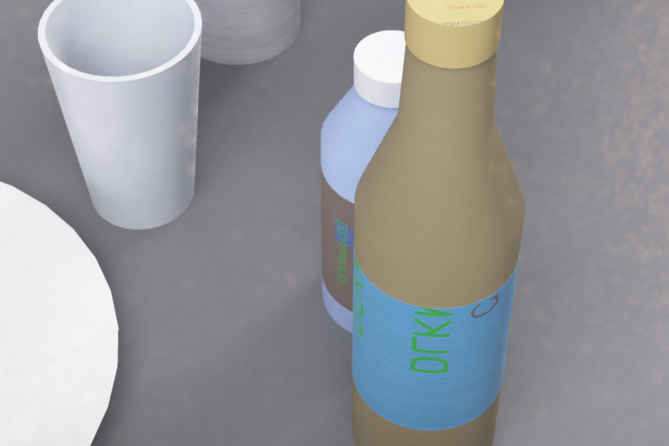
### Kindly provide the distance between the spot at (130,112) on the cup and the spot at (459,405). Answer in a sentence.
The Euclidean distance from the spot at (130,112) on the cup to the spot at (459,405) measures 189 mm.

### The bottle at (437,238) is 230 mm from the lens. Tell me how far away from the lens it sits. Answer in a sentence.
In camera coordinates, the bottle at (437,238) has a depth of 230 mm.

